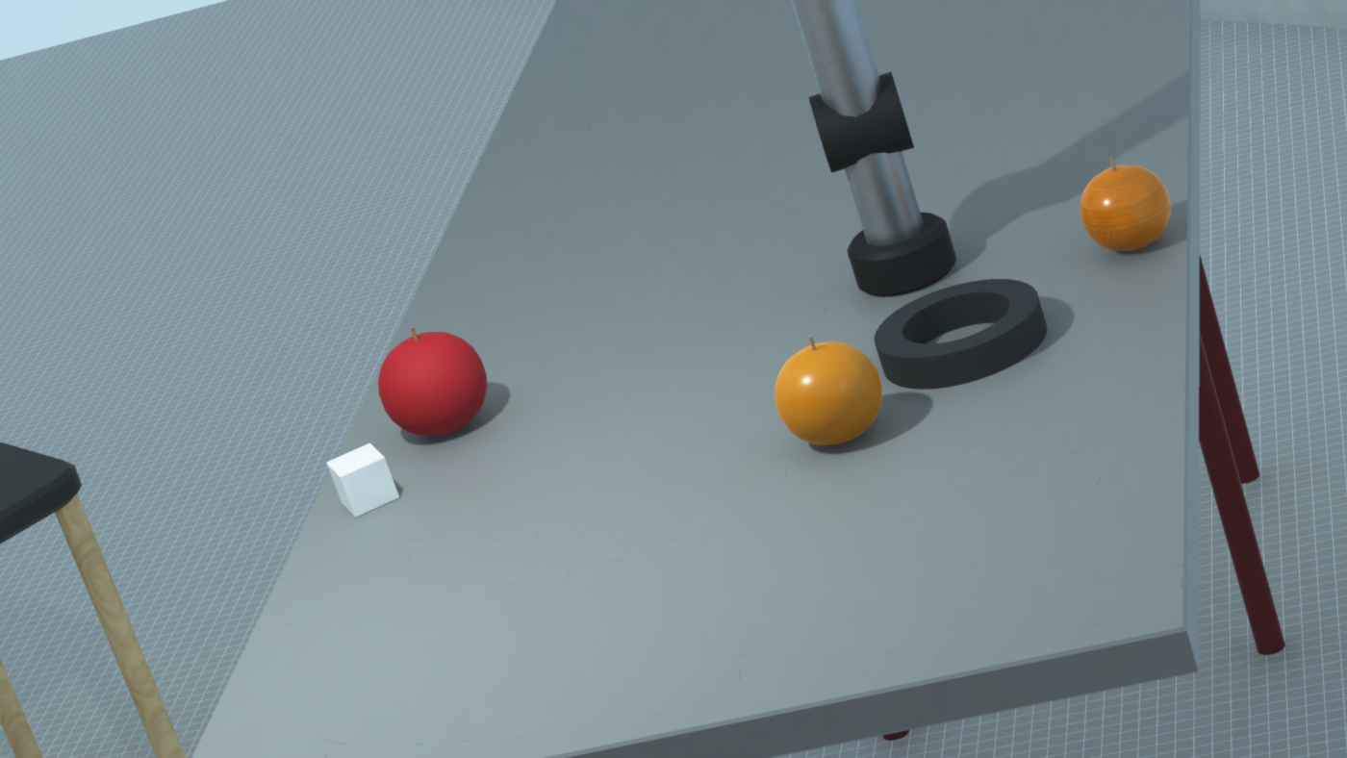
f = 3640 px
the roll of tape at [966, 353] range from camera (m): 2.43
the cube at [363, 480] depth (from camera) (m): 2.54
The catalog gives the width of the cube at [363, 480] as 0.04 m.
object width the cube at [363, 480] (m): 0.04
